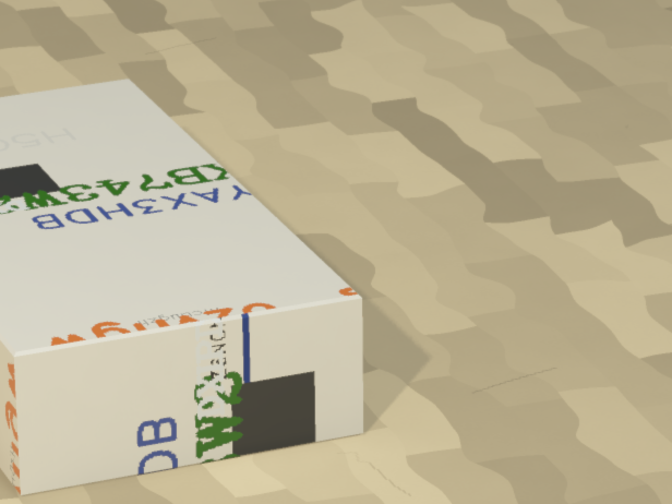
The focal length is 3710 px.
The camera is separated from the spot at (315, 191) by 1058 millimeters.
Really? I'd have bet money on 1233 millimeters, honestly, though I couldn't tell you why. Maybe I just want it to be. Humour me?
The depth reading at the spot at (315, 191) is 1058 millimeters.
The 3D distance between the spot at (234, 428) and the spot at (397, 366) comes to 68 millimeters.
